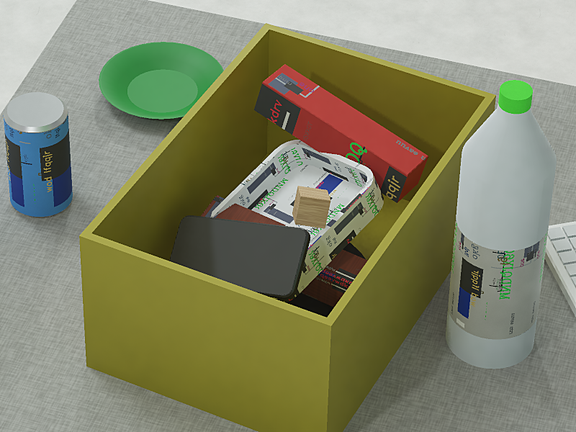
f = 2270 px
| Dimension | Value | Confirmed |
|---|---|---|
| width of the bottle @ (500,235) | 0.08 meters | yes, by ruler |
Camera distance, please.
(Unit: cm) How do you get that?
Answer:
Physical size ≈ 8.0 cm (from the question)
Endpoints: (456, 220), (548, 228)
Size in the image = √((548 − 456)² + (228 − 220)²) = 92 px
Distance = focal length × physical size ÷ size in the image = 2270 × 8.0 ÷ 92 = 197.4 cm
